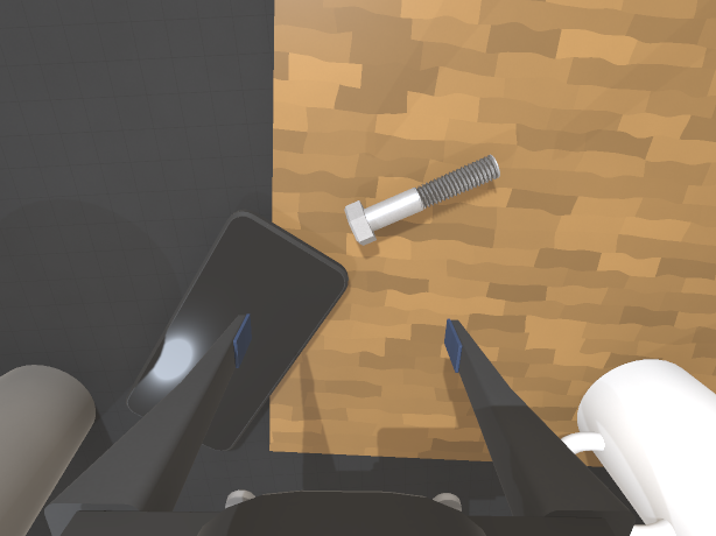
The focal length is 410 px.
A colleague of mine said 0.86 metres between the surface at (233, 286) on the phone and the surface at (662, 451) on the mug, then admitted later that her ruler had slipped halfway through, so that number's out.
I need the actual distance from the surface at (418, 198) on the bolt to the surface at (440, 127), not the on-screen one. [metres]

That's roughly 0.04 metres.

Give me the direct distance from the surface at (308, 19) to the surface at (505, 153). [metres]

The distance is about 0.11 metres.

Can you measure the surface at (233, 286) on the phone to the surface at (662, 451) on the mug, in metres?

My estimate is 0.22 metres.

